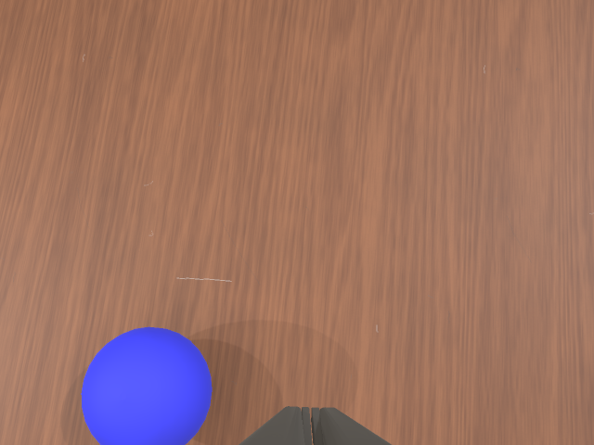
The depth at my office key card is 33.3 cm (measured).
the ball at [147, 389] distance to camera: 25 cm
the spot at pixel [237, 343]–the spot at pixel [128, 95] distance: 18.3 cm
